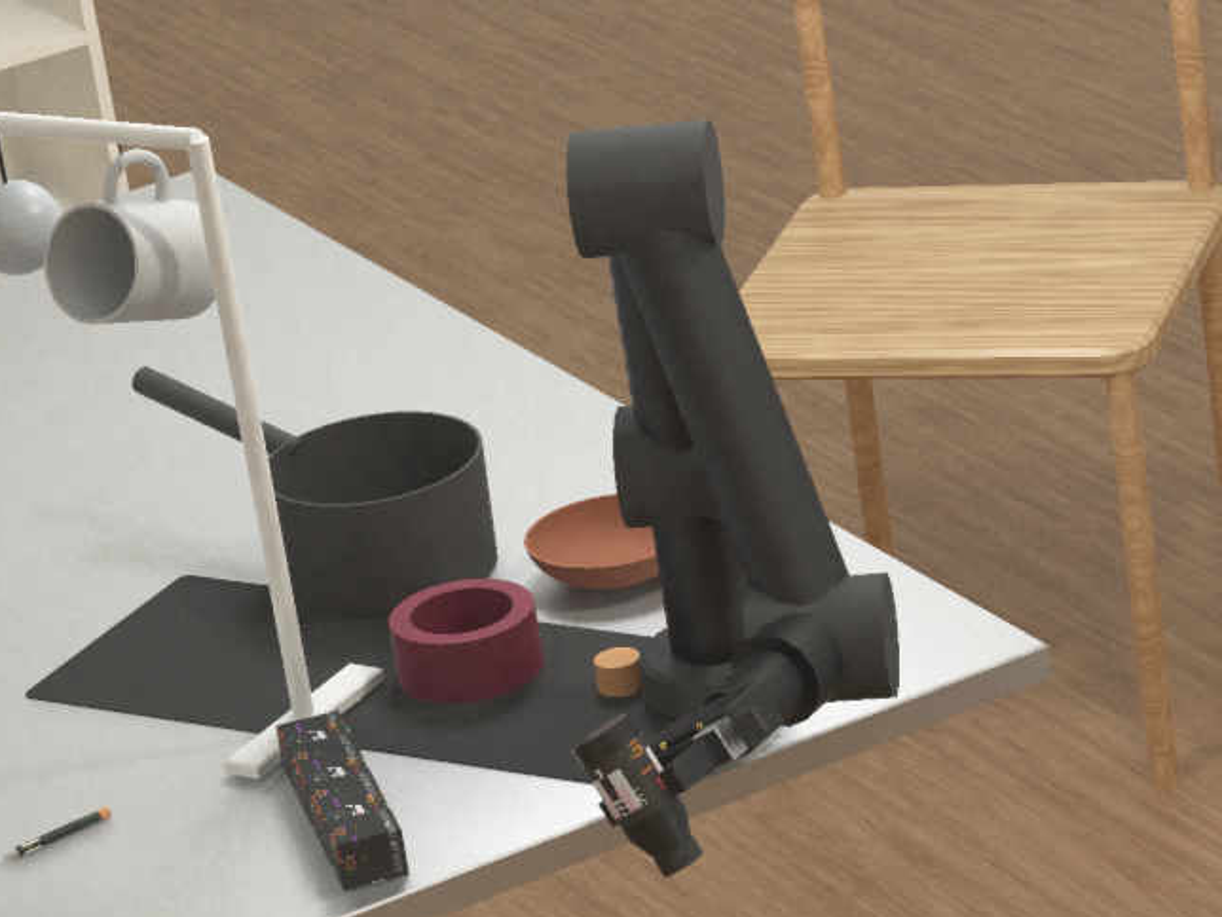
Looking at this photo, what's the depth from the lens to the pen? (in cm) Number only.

376

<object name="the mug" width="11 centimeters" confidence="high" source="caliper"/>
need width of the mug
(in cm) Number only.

11

